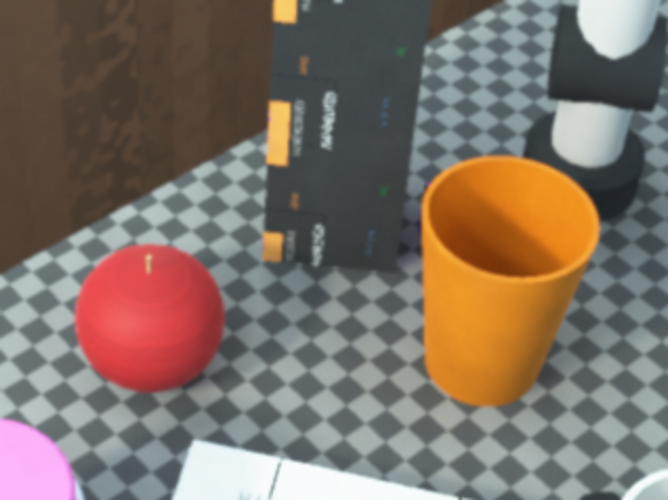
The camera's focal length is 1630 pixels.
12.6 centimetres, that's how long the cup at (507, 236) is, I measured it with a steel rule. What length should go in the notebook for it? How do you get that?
Real size ~ 12.6 cm (as stated)
Answer: 12.6 cm
